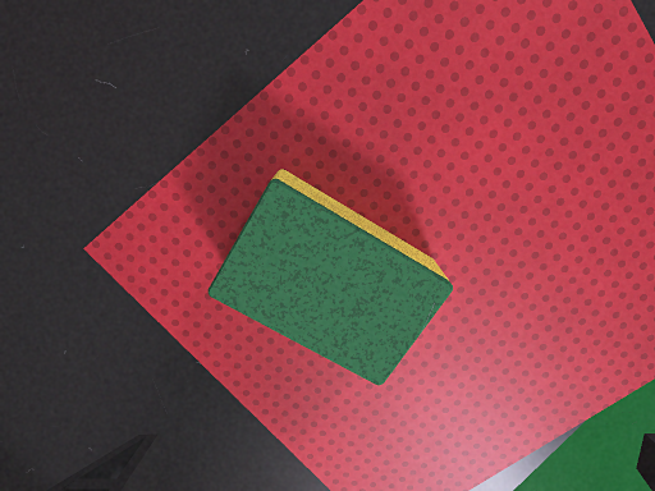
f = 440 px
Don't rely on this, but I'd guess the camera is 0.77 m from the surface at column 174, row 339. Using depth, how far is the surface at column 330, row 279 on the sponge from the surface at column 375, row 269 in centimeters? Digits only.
2.1
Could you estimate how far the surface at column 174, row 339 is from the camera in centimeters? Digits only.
25.8
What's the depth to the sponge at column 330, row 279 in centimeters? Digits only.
20.5
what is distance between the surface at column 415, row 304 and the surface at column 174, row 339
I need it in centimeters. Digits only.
14.2
